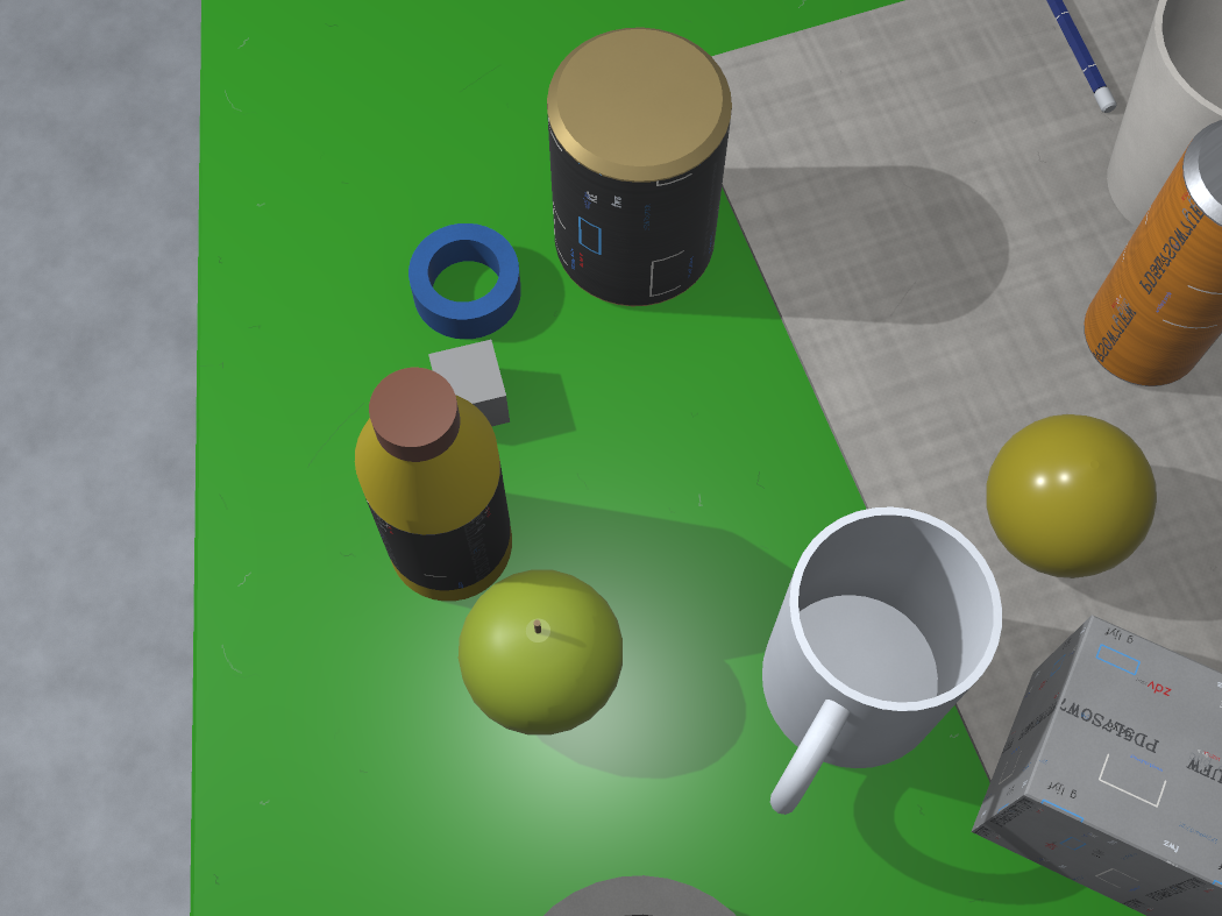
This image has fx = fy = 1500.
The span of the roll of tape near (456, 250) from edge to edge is 5 centimetres.
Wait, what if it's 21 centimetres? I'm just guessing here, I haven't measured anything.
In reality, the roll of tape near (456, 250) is 5 centimetres wide.
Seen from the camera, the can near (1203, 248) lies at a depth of 57 centimetres.
